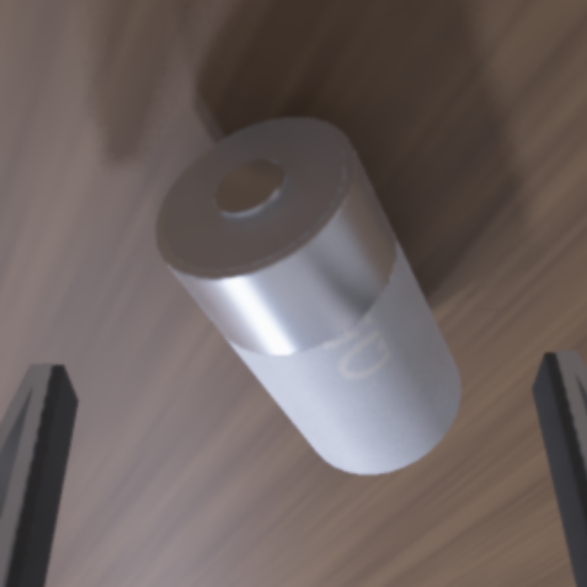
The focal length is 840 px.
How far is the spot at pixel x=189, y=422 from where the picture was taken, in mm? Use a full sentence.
The camera depth at the spot at pixel x=189, y=422 is 203 mm.
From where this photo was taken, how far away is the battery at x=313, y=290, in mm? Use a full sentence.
Measured from the camera, the battery at x=313, y=290 is 120 mm away.
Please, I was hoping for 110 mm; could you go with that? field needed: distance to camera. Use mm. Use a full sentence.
Relative to the camera, the battery at x=313, y=290 sits at a depth of 120 mm.
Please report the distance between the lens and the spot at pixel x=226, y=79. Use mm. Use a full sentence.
The distance from the camera to the spot at pixel x=226, y=79 is 131 mm.
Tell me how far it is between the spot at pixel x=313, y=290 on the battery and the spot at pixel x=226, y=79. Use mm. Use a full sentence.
The segment joining the spot at pixel x=313, y=290 on the battery and the spot at pixel x=226, y=79 has a length of 37 mm.
